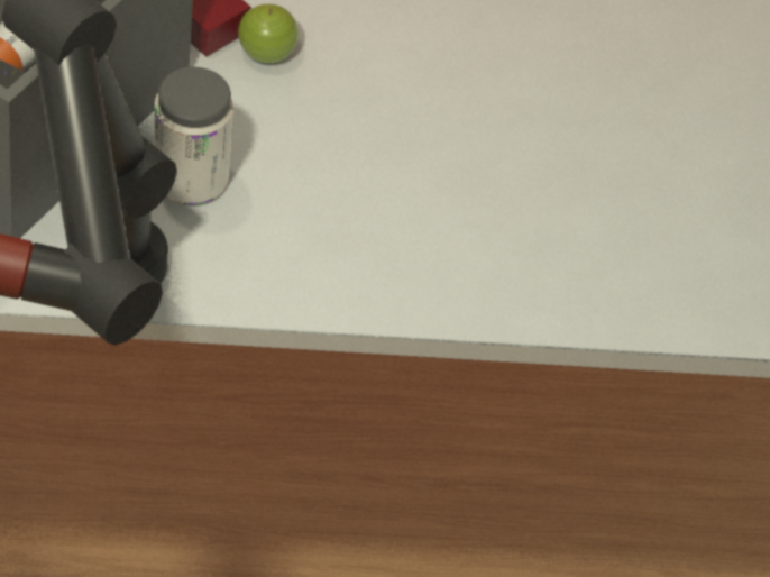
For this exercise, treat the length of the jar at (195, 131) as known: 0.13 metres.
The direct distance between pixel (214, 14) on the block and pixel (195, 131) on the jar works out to 0.22 metres.
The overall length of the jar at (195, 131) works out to 0.13 metres.
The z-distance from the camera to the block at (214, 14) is 2.73 metres.
